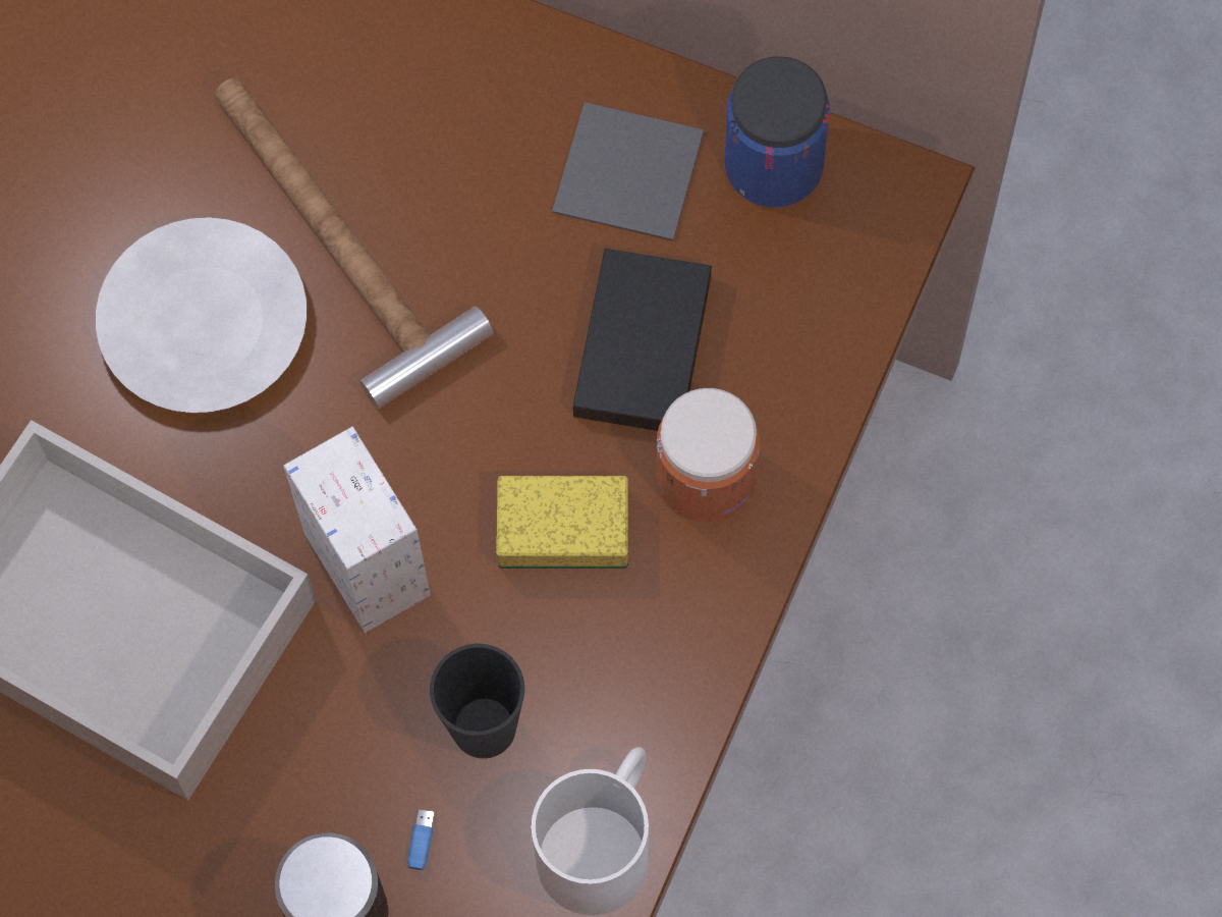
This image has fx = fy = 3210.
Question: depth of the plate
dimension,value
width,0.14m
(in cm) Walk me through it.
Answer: True span ≈ 14.0 cm (from the question)
Edges: (96, 315), (306, 315)
Apparent span = 306 - 96 = 210 px
Depth = focal length · true span / apparent span = 3210 · 14.0 / 210 = 214.0 cm
